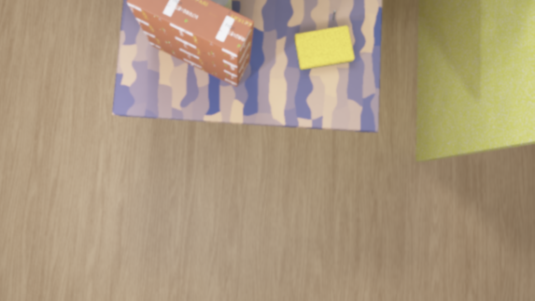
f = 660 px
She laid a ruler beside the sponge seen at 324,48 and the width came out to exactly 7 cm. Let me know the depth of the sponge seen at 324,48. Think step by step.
Physical span = 7.0 cm (your figure)
Opposite edges: (321, 30), (327, 65)
Span in pixels = √((327 − 321)² + (65 − 30)²) = 36 px
Depth = focal length × physical span ÷ span in pixels = 660 × 7.0 ÷ 36 = 128.3 cm
